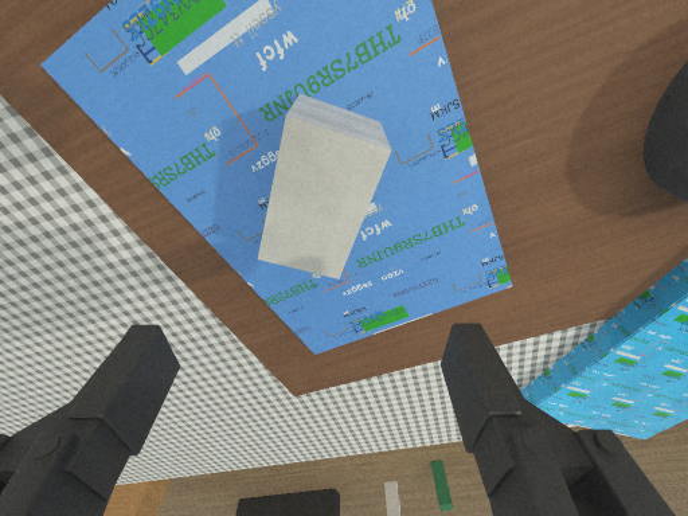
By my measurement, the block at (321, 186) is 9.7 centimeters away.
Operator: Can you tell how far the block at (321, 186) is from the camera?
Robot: You said it's 9.7 centimeters.
